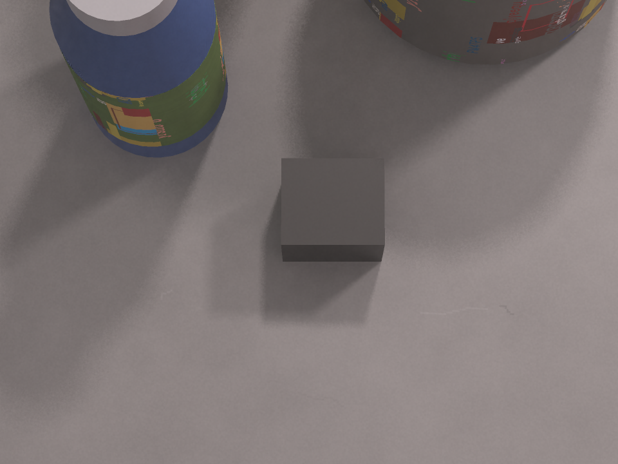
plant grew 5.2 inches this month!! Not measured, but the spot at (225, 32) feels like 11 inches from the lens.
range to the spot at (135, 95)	20 inches
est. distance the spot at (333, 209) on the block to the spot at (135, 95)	3 inches
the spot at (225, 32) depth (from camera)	23 inches
